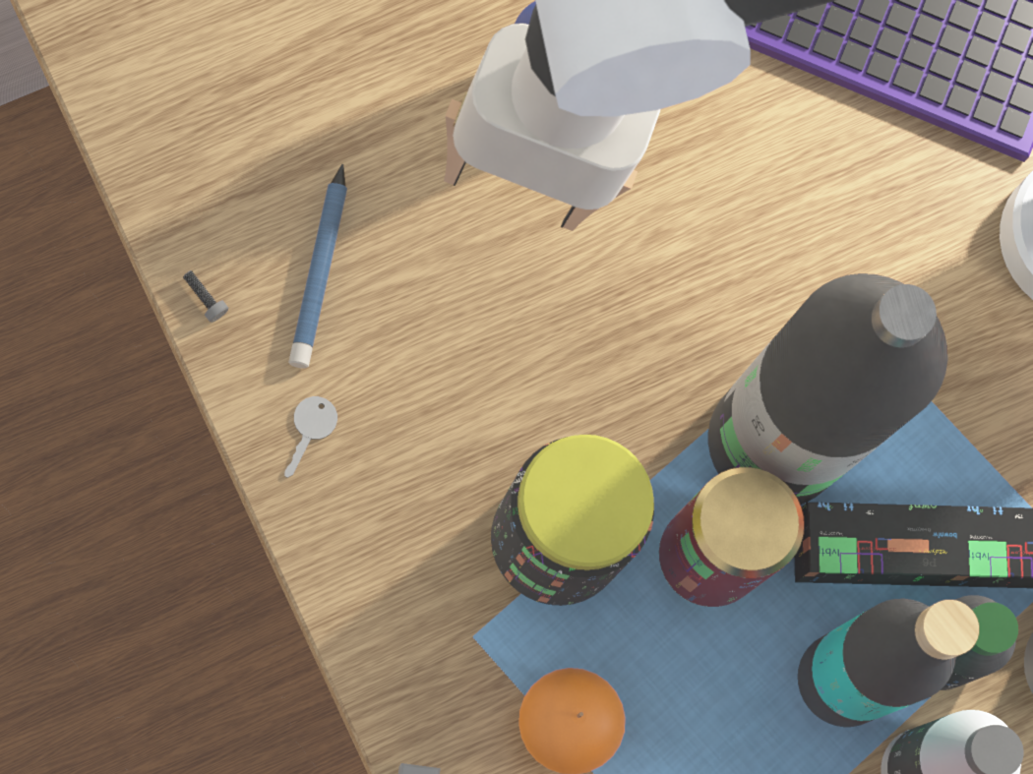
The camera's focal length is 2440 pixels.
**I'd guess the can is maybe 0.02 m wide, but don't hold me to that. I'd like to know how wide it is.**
0.06 m

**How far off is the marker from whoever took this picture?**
1.57 m

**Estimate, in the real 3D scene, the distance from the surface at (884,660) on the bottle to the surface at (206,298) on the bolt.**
0.48 m

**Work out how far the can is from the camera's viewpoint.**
1.42 m

